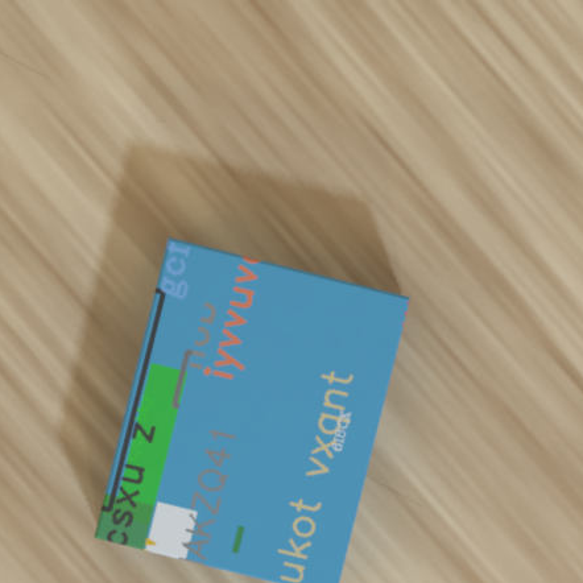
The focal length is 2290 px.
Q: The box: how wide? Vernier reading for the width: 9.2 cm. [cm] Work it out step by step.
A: Actual size = 9.2 cm (your figure)
No estimate is needed, so the answer is 9.2 cm.
